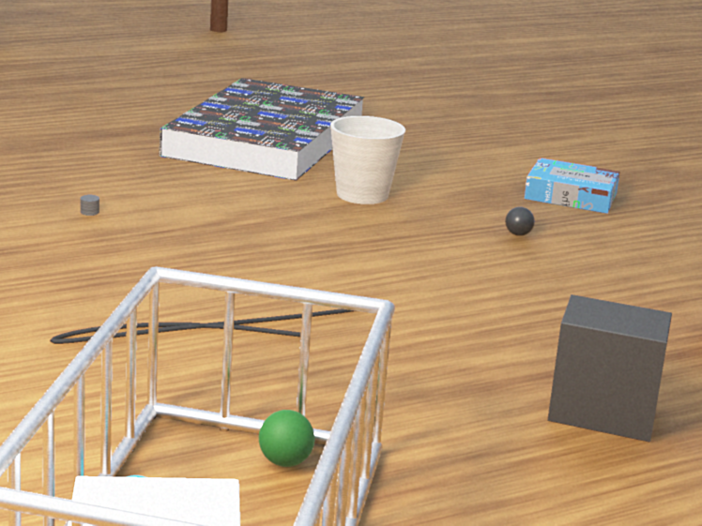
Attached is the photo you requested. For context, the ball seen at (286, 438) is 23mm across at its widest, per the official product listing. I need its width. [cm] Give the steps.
Real size = 2.3 cm, as given
So the width is 2.3 cm.
